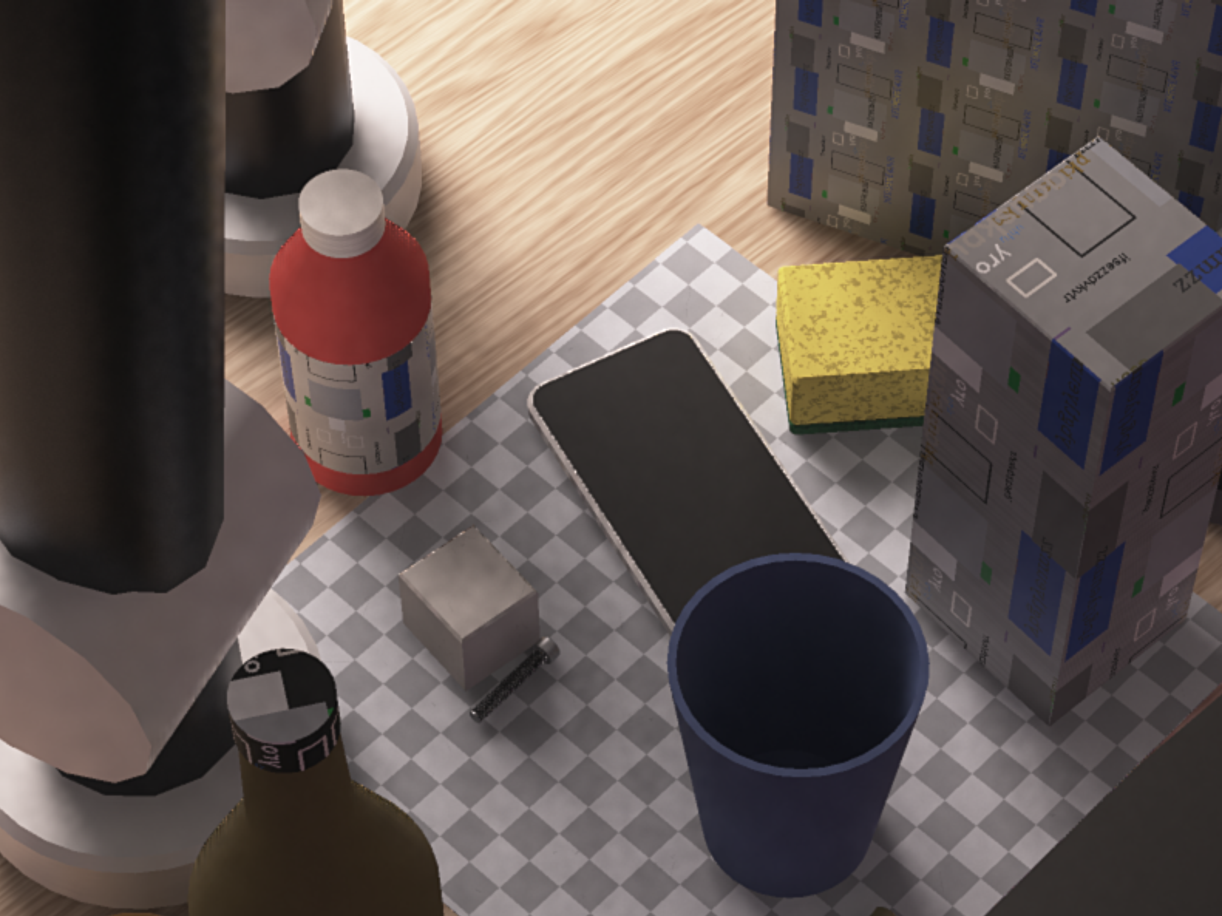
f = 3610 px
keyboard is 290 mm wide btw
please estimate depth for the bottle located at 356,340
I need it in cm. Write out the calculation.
True size: about 5.7 cm
Endpoints: (277, 340), (433, 325)
Size in pixels = sqrt((433 - 277)^2 + (340 - 325)^2) = 157 px
Distance = focal length * true size / size in pixels = 3610 * 5.7 / 157 = 131.1 cm
